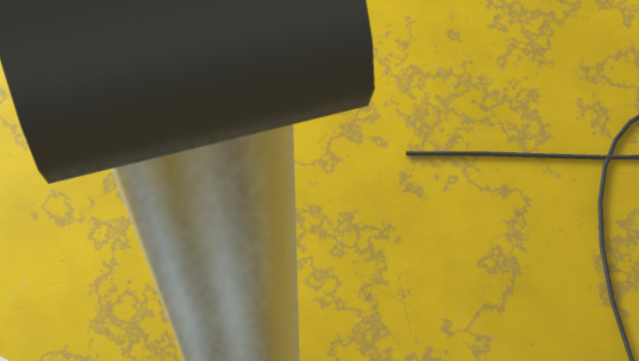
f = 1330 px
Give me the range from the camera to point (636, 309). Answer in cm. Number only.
93.8
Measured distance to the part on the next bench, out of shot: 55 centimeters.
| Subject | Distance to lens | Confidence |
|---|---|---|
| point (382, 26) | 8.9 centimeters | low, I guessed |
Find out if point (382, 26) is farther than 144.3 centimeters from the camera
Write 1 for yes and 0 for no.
0
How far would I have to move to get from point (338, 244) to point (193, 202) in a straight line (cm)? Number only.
63.2
